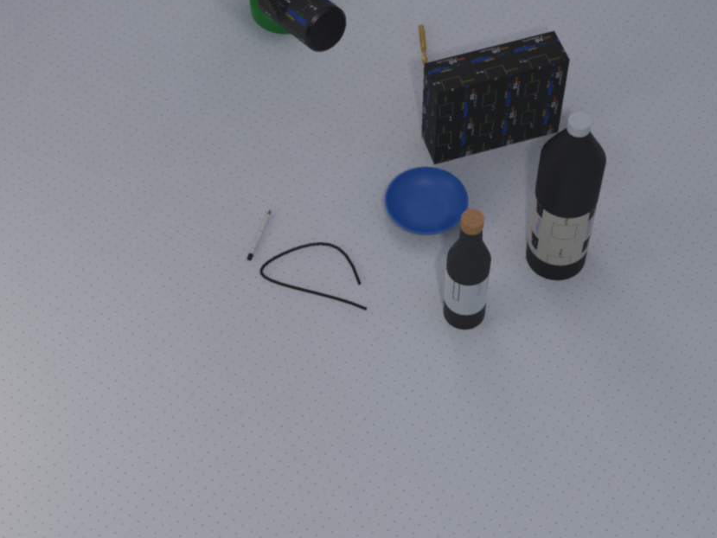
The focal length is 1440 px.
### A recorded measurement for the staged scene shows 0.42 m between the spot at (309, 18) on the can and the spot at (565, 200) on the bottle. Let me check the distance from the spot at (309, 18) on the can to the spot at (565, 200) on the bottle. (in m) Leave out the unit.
0.42

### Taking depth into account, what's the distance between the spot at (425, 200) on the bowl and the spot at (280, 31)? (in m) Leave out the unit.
0.41

